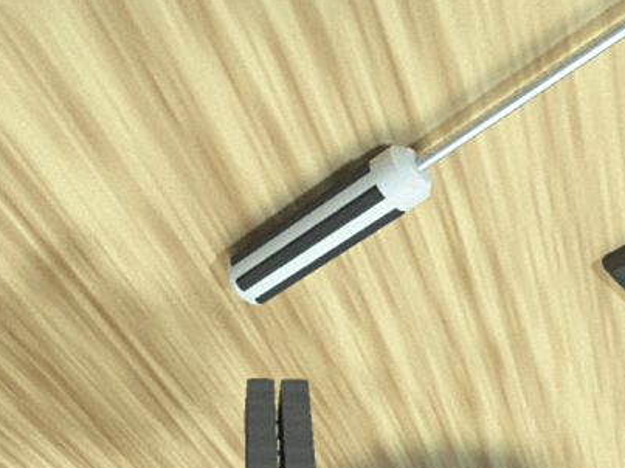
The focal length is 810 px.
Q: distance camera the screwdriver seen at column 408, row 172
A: 217 mm from the camera.
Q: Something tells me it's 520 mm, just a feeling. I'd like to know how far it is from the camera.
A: Estimated at 217 mm.
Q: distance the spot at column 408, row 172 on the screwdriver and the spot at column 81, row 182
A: About 94 mm, straight-line.
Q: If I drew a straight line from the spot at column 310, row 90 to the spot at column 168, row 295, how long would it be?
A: Looks like 93 mm.
